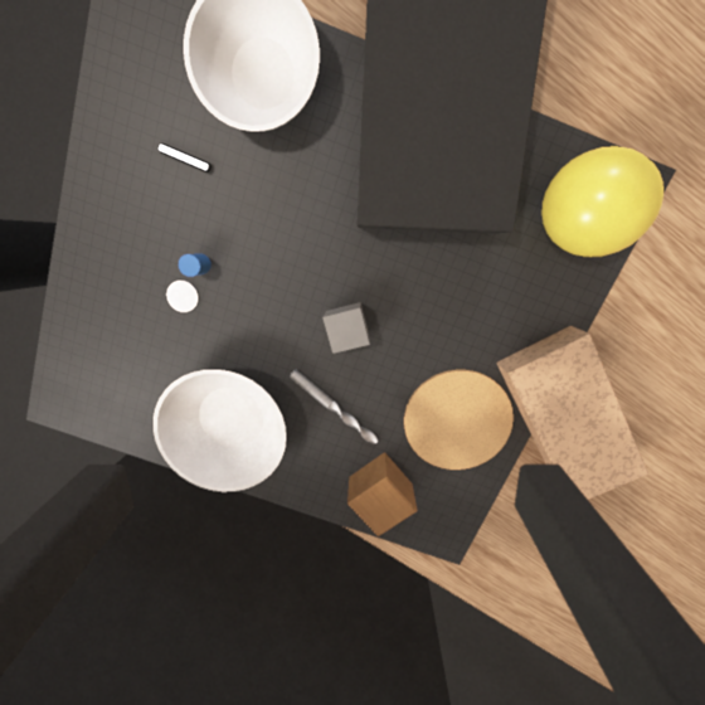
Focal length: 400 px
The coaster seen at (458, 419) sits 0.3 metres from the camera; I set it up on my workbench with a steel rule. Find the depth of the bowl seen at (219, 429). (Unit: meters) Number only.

0.31

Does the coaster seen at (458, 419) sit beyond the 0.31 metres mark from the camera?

no

